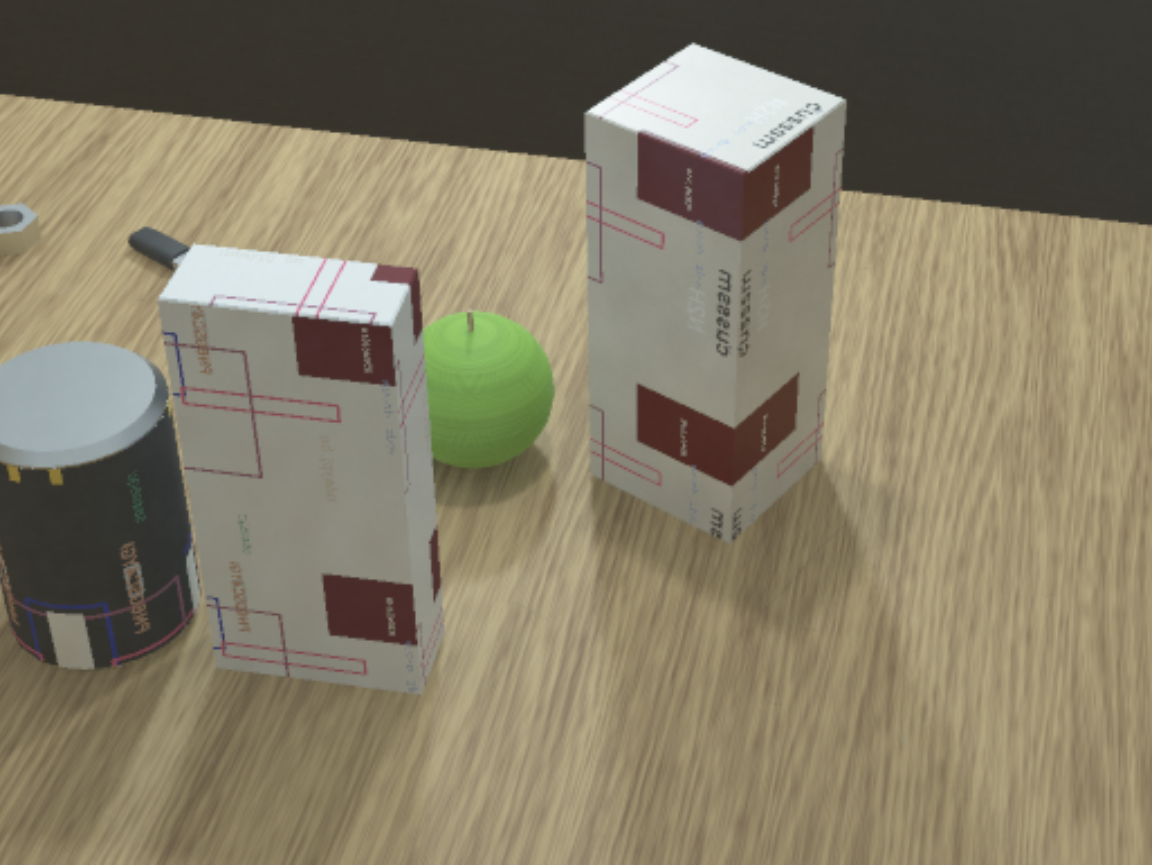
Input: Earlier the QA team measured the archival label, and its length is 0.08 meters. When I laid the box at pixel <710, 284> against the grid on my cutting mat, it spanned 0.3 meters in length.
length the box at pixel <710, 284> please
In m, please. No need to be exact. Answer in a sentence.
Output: The stated value is 0.3 meters.
